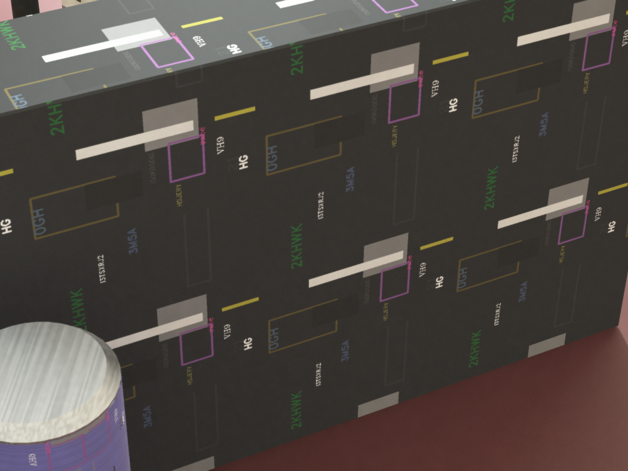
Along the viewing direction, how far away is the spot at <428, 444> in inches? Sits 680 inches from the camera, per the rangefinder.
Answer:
About 24.2 inches, going by the photo. Is 680 inches a typo?
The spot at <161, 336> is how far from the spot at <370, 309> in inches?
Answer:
3.5 inches.
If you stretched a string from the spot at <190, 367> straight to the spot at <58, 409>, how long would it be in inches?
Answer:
5 inches.
